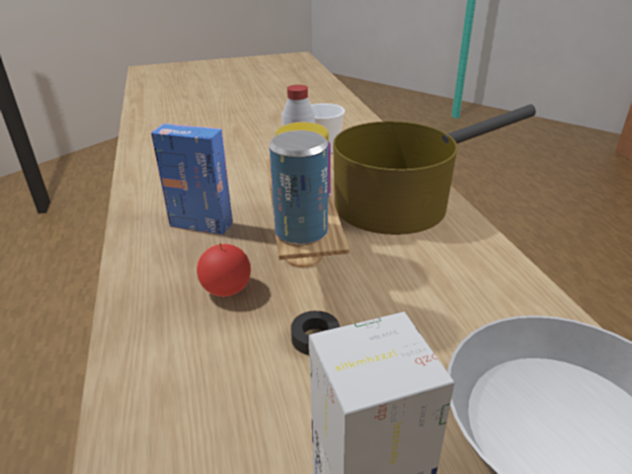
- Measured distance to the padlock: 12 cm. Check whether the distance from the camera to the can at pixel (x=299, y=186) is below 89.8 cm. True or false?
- true
